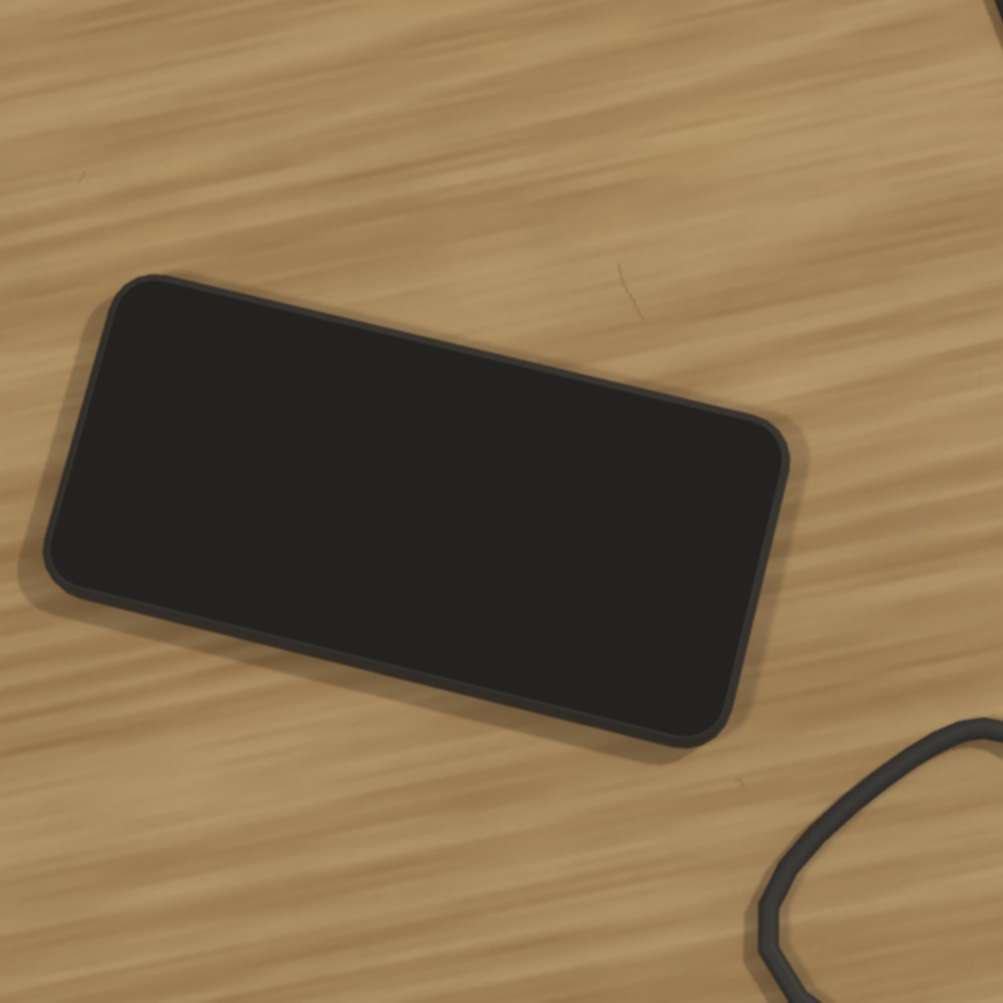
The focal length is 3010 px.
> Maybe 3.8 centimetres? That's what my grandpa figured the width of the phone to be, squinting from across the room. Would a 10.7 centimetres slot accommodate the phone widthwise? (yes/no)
Yes.
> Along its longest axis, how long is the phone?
About 15.6 centimetres.
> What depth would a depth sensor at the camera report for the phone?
About 66.5 centimetres.
